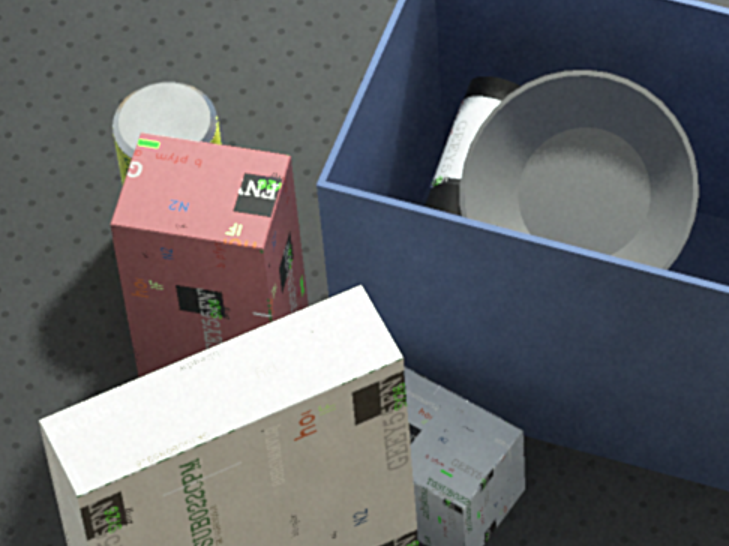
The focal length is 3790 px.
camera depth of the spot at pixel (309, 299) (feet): 8.1
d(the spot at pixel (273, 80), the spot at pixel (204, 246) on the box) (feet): 1
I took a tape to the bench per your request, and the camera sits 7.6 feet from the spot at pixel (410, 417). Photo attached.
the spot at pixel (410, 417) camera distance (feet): 7.6
